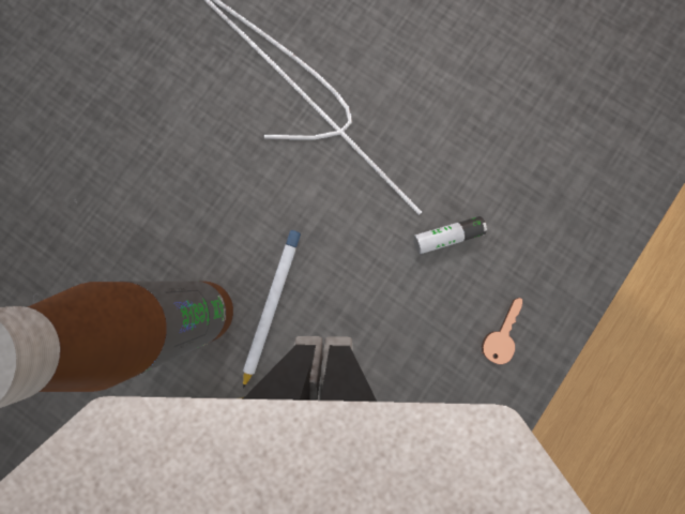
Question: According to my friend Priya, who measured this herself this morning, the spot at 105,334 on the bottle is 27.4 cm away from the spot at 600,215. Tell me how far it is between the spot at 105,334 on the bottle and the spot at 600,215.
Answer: 27.4 cm

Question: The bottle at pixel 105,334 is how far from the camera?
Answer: 9.9 cm

